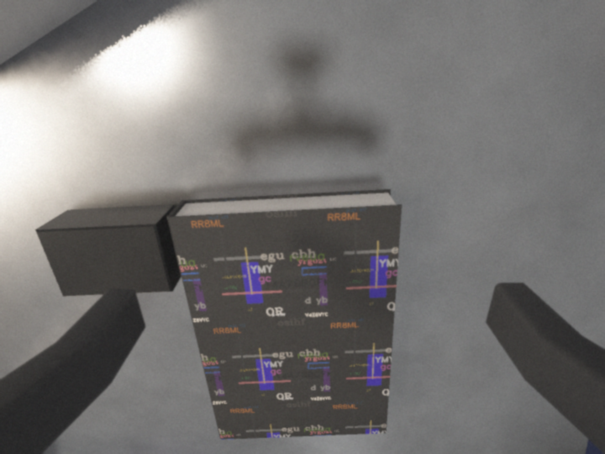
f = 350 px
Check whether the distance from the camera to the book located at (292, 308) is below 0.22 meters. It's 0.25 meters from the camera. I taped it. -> No
